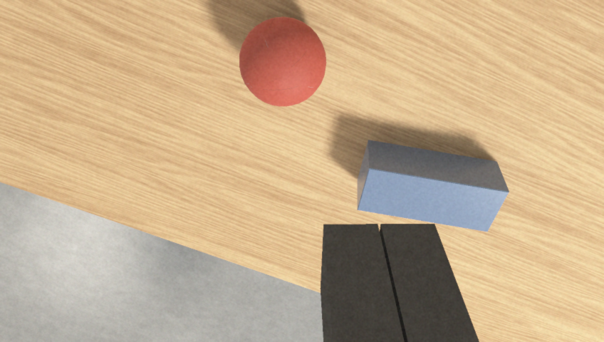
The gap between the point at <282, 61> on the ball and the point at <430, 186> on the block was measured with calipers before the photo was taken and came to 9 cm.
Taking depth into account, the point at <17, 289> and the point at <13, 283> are 4 cm apart.
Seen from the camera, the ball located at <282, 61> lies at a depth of 17 cm.
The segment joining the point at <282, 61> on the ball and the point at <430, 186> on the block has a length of 9 cm.
